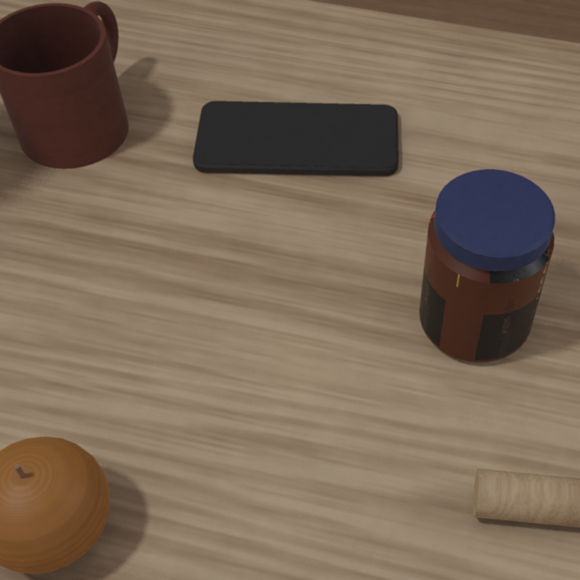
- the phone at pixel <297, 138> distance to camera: 64.2 centimetres
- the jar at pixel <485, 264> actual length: 11.2 centimetres
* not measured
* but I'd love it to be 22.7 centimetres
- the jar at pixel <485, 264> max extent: 11.2 centimetres
